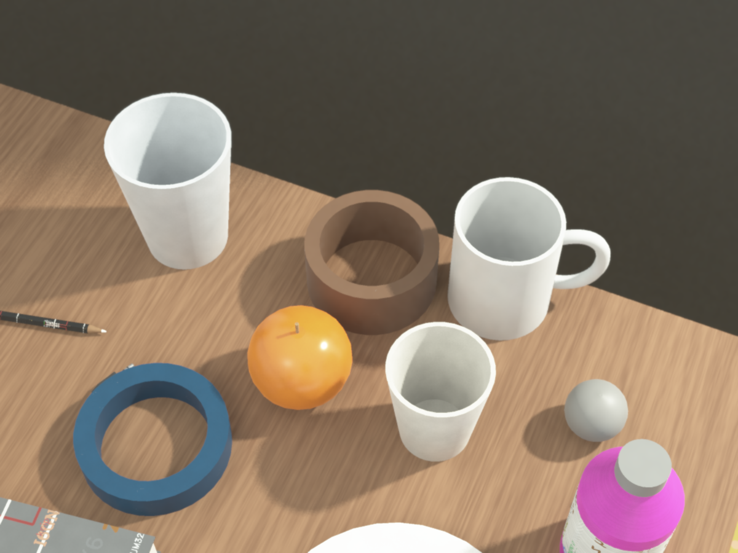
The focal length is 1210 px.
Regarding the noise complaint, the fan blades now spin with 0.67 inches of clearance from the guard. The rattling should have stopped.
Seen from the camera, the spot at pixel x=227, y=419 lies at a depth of 32.4 inches.
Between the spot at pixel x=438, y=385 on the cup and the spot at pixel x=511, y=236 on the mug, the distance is 5.3 inches.
